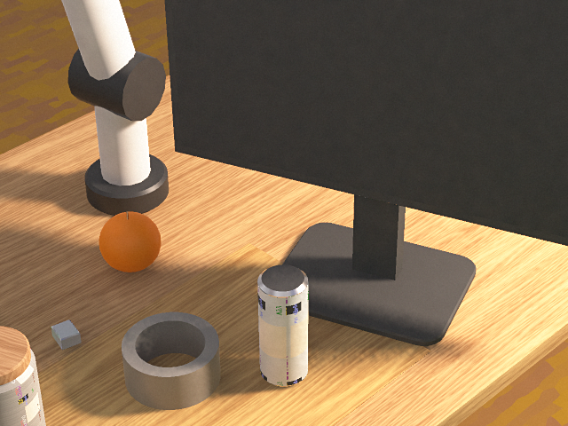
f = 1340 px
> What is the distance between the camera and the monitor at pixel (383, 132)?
1.47m
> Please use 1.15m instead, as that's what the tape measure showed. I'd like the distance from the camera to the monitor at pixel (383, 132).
1.15m
